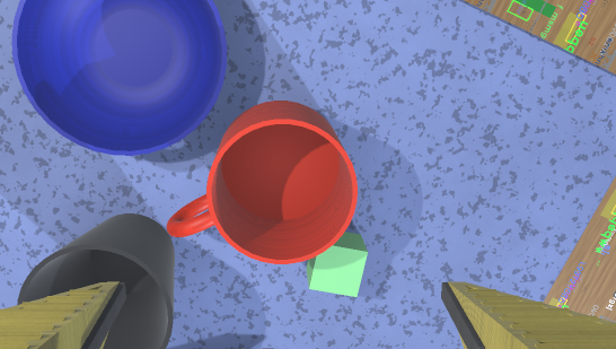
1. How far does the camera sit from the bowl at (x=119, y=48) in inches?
16 inches
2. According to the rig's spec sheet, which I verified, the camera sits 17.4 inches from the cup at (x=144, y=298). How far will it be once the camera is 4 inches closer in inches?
13.4 inches
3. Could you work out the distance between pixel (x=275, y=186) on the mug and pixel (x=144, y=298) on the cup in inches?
4.9 inches
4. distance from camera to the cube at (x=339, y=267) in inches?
16.7 inches
